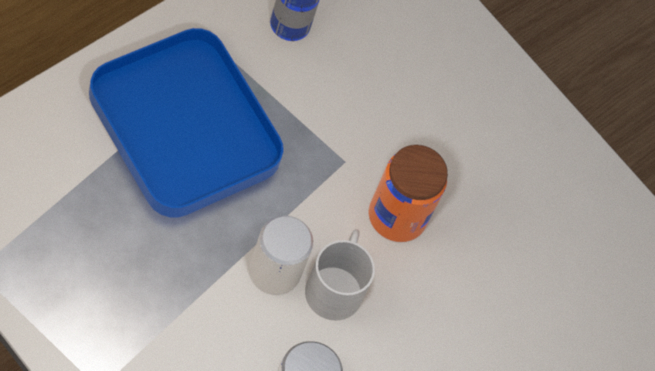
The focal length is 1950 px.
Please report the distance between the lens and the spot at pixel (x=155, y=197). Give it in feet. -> around 8.9ft
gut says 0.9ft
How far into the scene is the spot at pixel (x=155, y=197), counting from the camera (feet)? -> around 8.9ft
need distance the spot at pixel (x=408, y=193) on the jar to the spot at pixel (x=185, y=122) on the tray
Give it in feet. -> around 1.2ft
